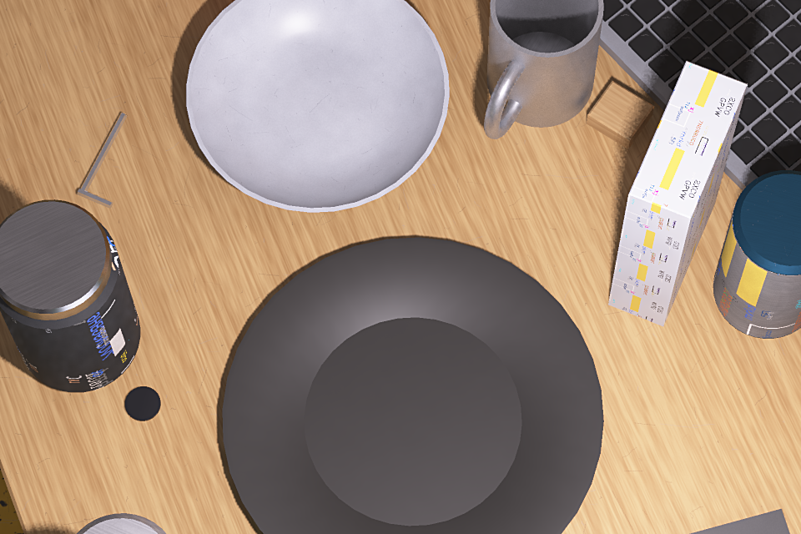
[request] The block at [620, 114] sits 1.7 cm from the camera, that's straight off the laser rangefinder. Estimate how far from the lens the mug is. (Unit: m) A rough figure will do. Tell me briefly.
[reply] Close to 1.6m.
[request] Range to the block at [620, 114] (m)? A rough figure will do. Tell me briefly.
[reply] I think there's been a mix-up: it looks like 1.7m, not 1.7 cm.
